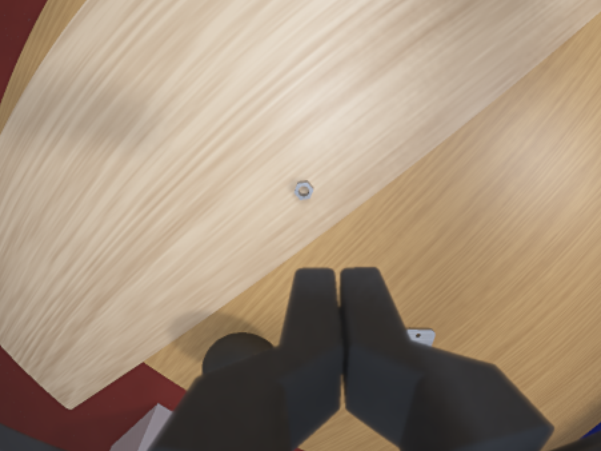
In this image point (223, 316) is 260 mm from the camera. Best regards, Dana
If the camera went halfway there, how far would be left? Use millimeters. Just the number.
130
